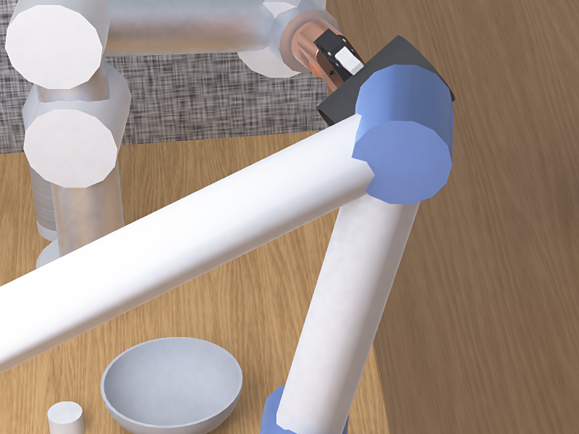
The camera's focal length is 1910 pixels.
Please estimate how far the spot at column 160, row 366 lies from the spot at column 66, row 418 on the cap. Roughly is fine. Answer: Roughly 0.1 meters.
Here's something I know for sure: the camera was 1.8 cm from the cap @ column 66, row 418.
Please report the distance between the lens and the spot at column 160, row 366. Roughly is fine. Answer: The spot at column 160, row 366 sits about 1.8 meters away.
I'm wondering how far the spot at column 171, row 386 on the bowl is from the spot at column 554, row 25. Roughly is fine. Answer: Roughly 2.2 meters.
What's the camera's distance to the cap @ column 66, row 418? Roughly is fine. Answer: It looks closer to 1.8 meters, so I'd double-check that 1.8 cm.
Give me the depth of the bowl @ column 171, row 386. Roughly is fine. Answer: Approximately 1.8 meters.
